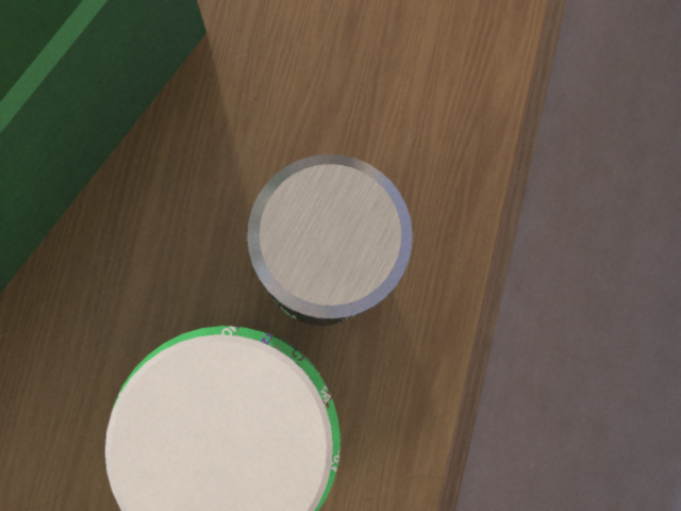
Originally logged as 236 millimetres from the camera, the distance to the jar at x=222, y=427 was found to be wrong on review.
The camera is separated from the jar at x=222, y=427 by 300 millimetres.
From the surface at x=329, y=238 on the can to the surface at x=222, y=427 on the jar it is 67 millimetres.
